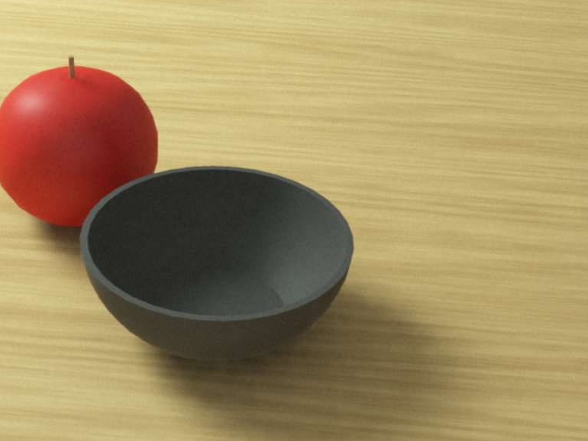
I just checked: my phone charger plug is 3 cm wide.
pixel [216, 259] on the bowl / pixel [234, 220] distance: 1.9 cm
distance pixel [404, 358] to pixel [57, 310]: 14.5 cm
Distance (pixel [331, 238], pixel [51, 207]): 12.4 cm
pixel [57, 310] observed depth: 49.8 cm
